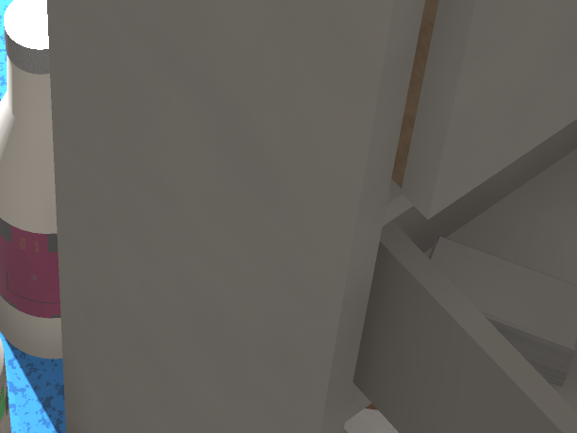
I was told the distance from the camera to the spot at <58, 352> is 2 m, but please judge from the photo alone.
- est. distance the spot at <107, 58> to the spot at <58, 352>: 0.351 m
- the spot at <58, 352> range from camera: 1.046 m
